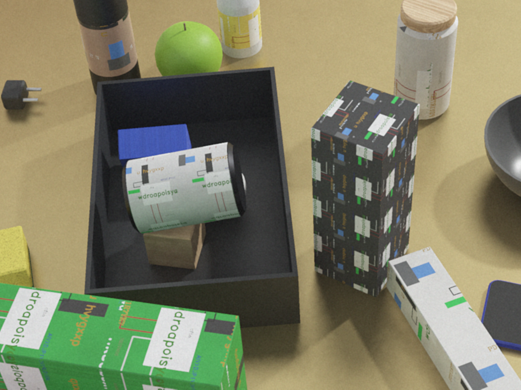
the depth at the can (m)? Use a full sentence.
The can sits 0.99 m from the camera.
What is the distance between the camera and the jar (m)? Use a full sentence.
The jar is at a depth of 1.121 m.
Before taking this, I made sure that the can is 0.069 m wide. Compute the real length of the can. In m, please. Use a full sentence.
The longest visible dimension of the can is 0.109 m.
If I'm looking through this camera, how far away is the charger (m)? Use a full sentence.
The depth of the charger is 1.177 m.
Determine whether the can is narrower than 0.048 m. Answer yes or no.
No.
